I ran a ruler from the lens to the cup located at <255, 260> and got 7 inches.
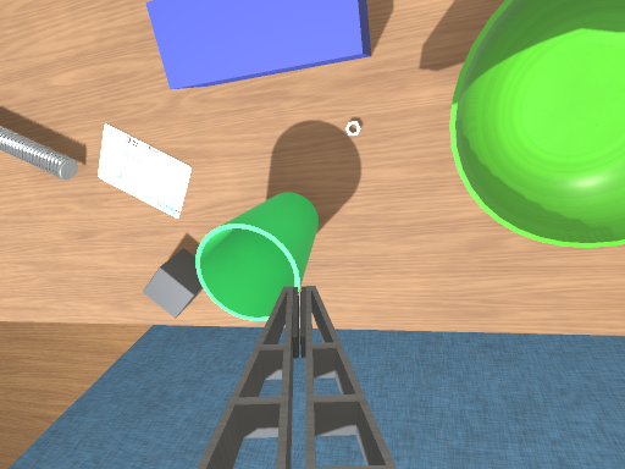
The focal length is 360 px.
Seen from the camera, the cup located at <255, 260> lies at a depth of 7 inches.
